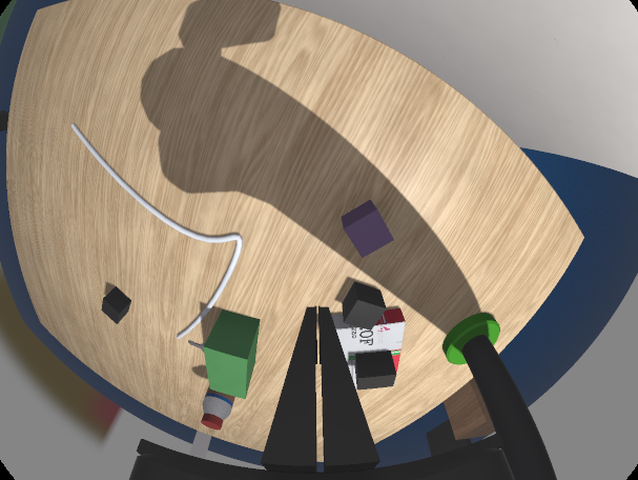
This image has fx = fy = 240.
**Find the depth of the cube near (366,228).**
Somewhere near 0.192 meters.

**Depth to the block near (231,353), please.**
Approximately 0.219 meters.

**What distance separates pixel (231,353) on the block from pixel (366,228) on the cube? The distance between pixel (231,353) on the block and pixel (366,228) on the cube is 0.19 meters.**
It comes to 0.19 meters.

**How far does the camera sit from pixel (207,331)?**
That's 0.306 meters.

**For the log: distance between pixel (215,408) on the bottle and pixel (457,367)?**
Straight line: 0.4 meters.

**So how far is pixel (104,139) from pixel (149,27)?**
Straight line: 0.144 meters.

